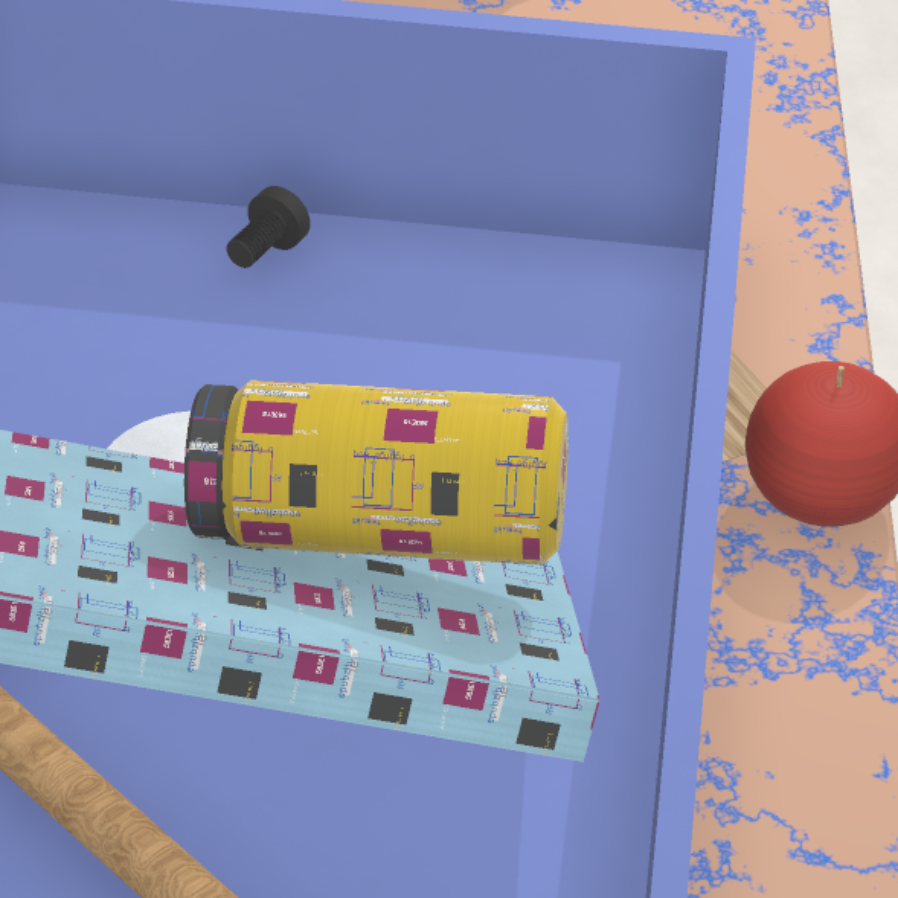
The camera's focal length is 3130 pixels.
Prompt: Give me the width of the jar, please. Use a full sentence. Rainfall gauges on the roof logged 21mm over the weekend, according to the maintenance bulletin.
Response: The width of the jar is 65mm.

